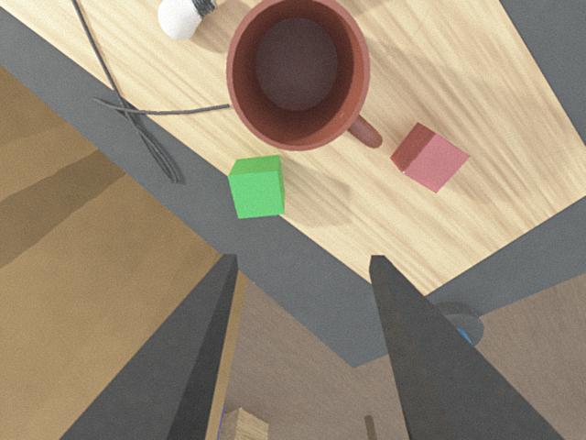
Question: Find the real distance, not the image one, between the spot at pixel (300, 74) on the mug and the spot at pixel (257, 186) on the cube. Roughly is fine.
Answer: They're about 10 cm apart.

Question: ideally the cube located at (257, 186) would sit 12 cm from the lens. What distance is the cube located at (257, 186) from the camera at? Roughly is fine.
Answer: I'd say 24 cm.

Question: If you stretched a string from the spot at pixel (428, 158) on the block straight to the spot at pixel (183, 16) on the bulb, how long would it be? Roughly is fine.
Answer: 21 cm

